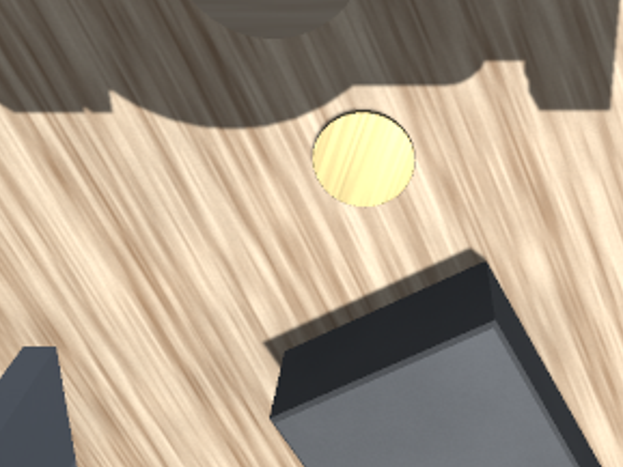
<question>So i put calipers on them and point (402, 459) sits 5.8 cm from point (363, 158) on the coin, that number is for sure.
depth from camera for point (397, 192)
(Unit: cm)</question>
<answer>17.4</answer>
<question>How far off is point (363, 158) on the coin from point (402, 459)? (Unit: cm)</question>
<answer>5.8</answer>
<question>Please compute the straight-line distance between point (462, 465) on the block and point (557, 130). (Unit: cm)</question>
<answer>6.7</answer>
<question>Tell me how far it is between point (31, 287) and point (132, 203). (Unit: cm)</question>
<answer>3</answer>
